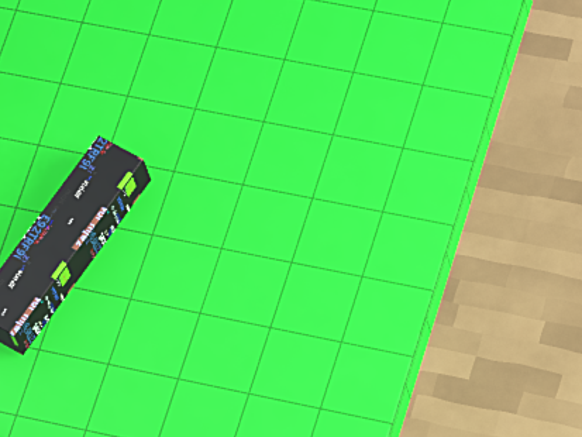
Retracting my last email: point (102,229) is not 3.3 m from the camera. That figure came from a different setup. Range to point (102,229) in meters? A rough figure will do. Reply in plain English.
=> The depth is 3.4 m.
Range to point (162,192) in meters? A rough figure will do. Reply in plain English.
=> Approximately 3.5 m.
